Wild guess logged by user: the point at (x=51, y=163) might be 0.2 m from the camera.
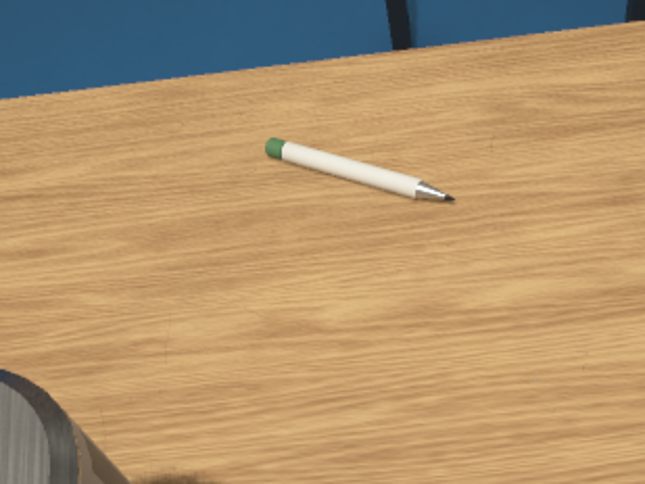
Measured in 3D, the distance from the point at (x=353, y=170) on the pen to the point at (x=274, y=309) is 0.07 m.
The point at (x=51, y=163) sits 0.42 m from the camera.
